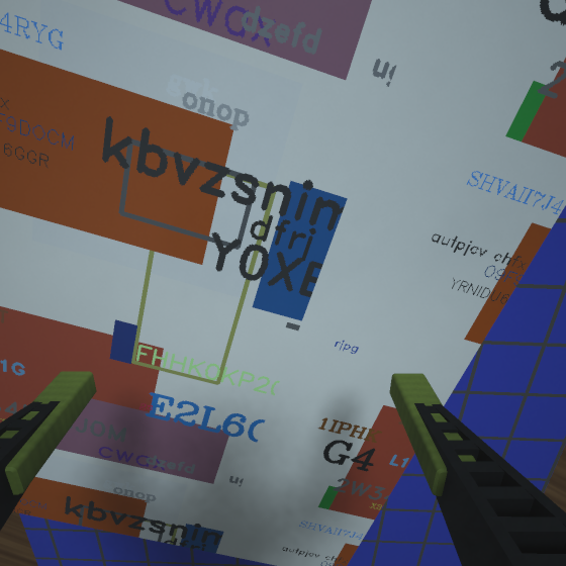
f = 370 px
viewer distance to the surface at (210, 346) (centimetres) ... 15.4
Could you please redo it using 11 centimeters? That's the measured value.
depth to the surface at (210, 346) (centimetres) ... 11
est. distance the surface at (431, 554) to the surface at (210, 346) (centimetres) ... 12.5
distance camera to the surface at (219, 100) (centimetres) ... 8.4
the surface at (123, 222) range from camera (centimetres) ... 9.6
